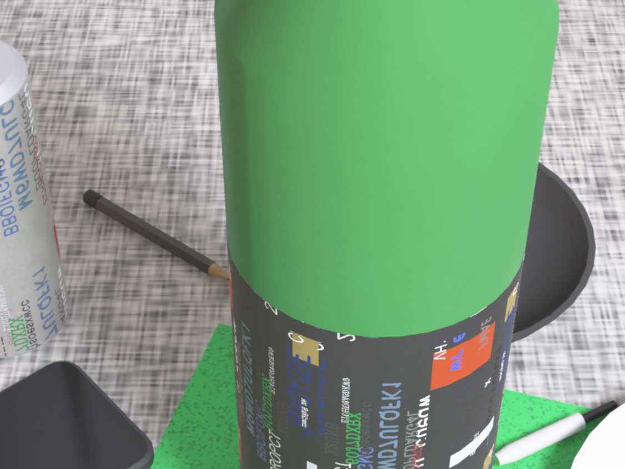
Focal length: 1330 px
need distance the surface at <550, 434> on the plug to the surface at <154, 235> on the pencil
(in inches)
~8in
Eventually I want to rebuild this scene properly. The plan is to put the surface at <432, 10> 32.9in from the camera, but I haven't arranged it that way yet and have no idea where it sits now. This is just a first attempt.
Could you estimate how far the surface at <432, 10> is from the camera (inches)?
~11.9in
